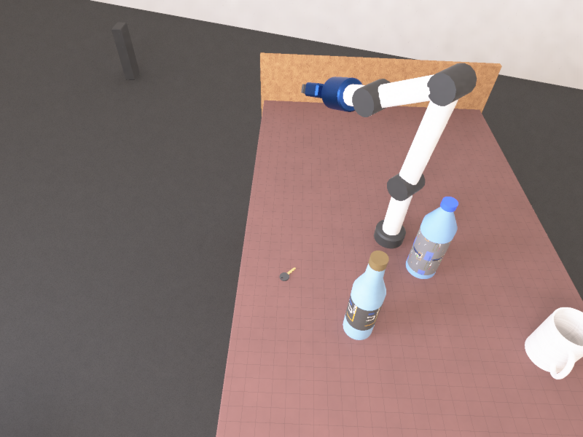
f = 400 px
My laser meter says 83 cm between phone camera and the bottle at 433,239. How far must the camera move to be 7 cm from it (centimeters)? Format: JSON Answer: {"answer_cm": 76}
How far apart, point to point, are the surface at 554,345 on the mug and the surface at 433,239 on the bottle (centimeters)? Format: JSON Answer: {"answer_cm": 28.7}
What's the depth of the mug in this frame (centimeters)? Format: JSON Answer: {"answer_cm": 73.9}
